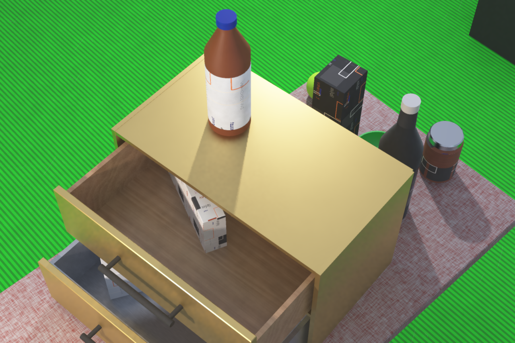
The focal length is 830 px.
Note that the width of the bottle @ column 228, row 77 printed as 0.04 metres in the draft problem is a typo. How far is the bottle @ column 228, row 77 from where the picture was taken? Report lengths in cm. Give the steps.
Real size ~ 6.8 cm
Edges: (205, 72), (250, 72)
Size in pixels = 250 - 205 = 45 px
Distance from the camera = focal length * real size / size in pixels = 830 * 6.8 / 45 = 125.4 cm
